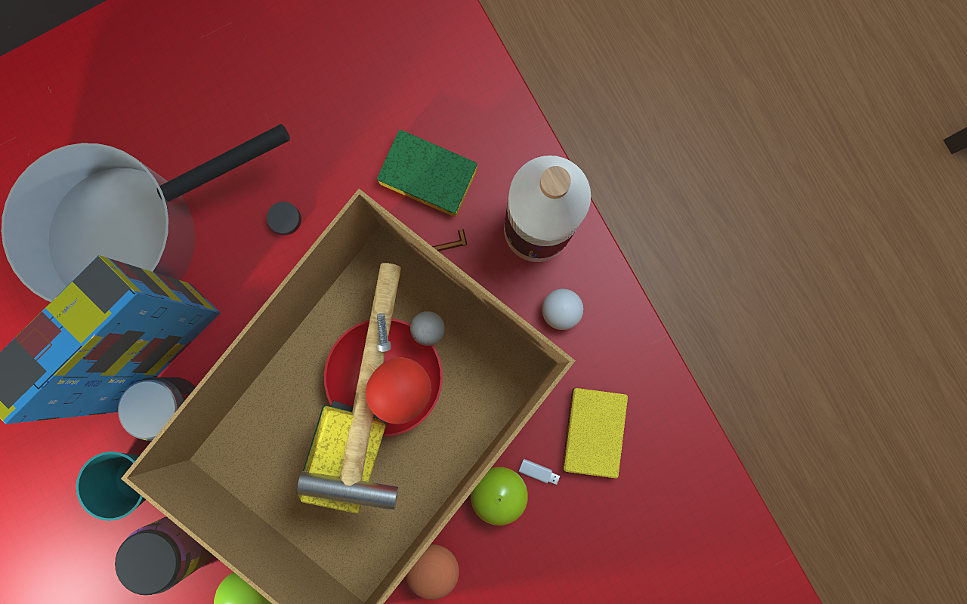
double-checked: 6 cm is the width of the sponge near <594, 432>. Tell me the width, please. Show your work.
Actual size = 6.0 cm (given)
There's nothing to calculate: the width is 6.0 cm.
